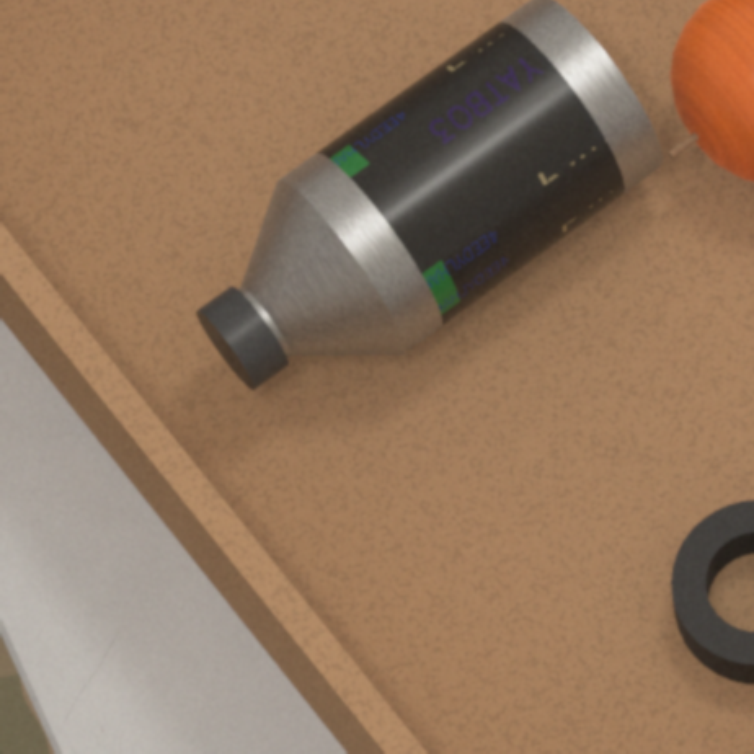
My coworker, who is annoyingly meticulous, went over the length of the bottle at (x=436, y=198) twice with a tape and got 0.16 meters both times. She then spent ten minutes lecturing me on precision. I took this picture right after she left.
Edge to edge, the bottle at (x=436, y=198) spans 0.07 meters.
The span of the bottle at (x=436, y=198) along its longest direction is 0.16 meters.
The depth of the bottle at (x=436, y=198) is 1.74 meters.
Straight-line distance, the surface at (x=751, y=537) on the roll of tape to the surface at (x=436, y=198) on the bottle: 0.15 meters.
